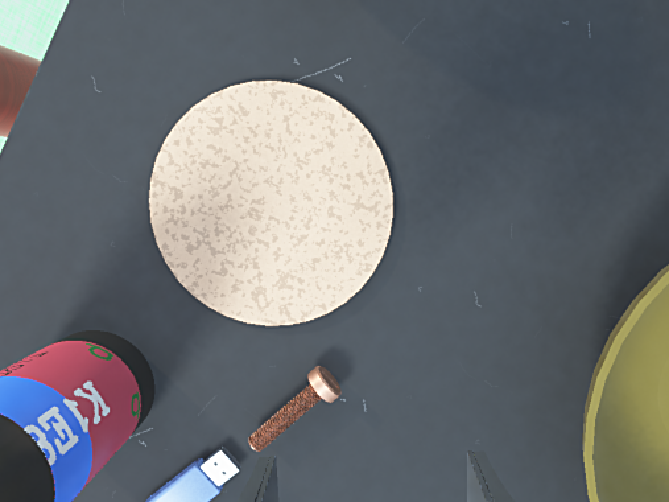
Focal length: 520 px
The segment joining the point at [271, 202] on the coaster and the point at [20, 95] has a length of 43.2 centimeters.
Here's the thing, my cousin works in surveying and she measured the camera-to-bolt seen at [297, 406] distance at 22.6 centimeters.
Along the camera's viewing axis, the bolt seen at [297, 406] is 22.6 centimeters out.
